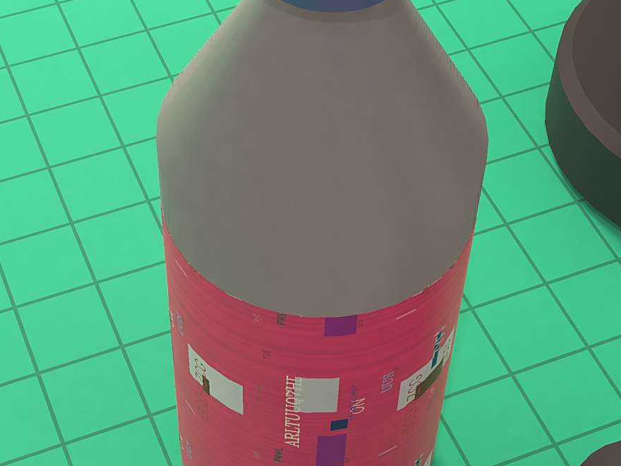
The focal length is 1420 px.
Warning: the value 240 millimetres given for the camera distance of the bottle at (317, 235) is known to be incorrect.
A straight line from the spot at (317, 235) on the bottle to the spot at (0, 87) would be 250 millimetres long.
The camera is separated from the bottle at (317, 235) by 274 millimetres.
